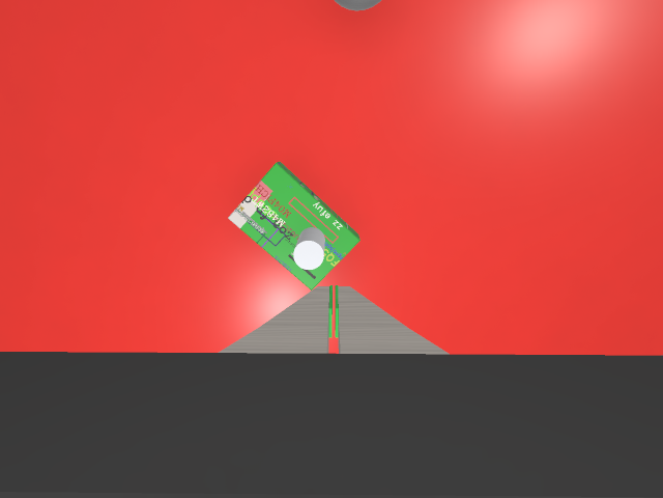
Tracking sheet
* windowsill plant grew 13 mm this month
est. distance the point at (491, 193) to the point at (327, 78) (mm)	180
